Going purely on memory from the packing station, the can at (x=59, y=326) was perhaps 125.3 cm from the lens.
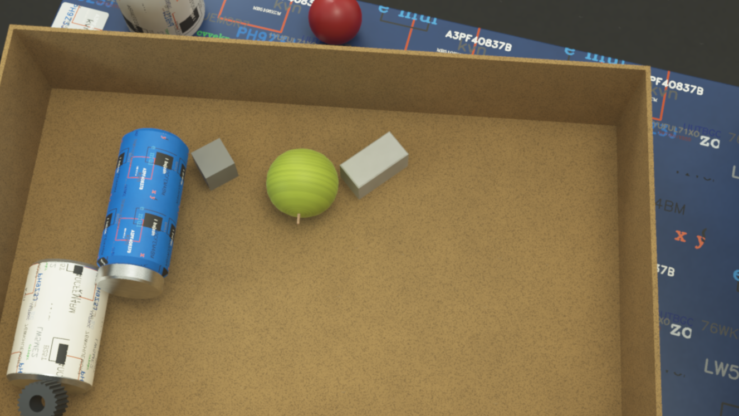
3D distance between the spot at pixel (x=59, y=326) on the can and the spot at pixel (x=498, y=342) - 40.1 cm
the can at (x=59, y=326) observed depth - 85.7 cm
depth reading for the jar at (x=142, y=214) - 87.9 cm
